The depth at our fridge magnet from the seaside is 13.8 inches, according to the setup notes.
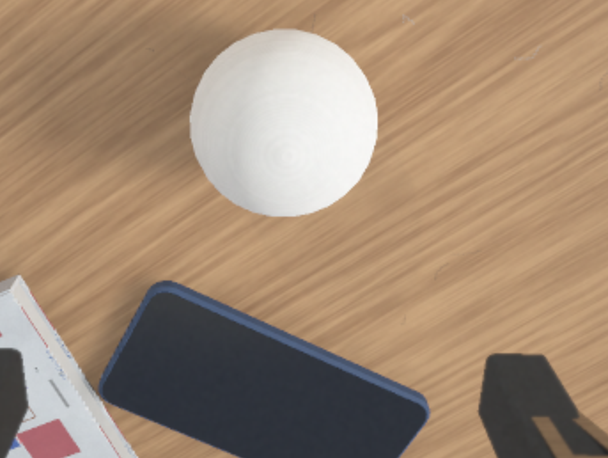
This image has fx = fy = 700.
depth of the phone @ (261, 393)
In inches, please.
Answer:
13.2 inches.
